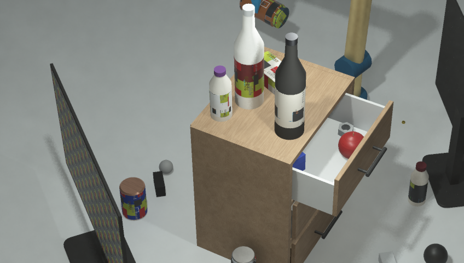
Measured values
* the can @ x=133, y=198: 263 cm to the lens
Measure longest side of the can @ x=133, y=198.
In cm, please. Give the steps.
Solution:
Depth: about 263.0 cm, as given
Endpoints: (131, 177), (136, 219)
Apparent size = sqrt((136 - 131)^2 + (219 - 177)^2) = 42 px
Focal length: about 1130 px
Real size = depth * apparent size / focal length = 263.0 * 42 / 1130 = 9.8 cm
